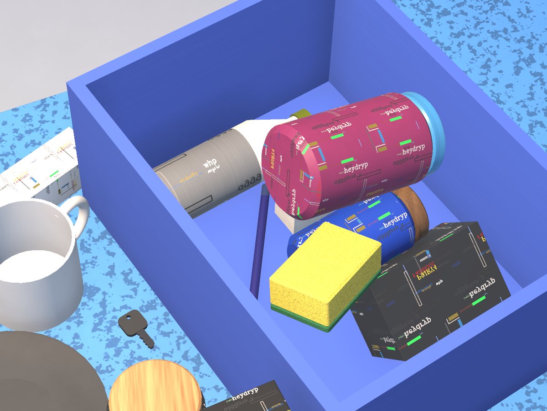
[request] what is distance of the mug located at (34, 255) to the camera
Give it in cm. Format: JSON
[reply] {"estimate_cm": 129.5}
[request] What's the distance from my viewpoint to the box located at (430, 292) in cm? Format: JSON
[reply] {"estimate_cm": 119.3}
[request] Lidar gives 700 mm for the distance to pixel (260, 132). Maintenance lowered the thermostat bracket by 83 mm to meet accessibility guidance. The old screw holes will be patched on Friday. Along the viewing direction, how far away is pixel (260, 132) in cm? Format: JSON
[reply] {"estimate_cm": 70}
